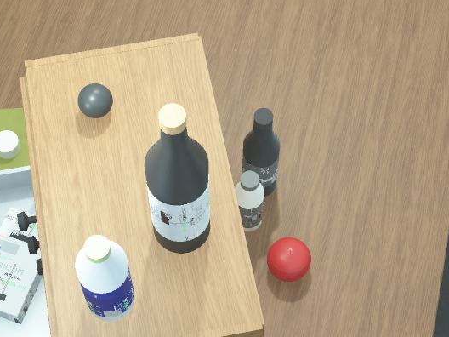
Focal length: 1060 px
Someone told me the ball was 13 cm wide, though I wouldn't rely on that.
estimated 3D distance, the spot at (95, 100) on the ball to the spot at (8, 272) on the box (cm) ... 40
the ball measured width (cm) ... 5
